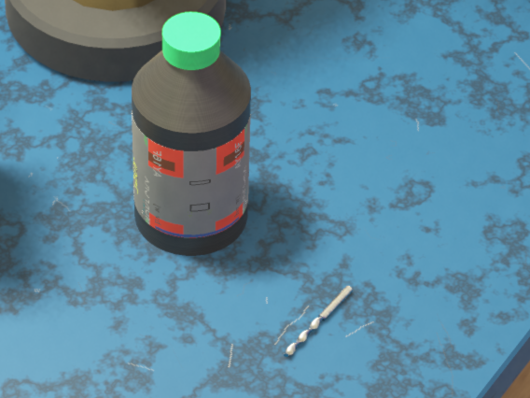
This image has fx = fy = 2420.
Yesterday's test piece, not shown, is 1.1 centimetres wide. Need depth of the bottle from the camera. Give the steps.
True size ≈ 6.2 cm
Edge pixels: (132, 134), (249, 134)
Size in pixels = 249 − 132 = 117 px
Distance from the camera = focal length × true size ÷ size in pixels = 2420 × 6.2 ÷ 117 = 128.2 cm
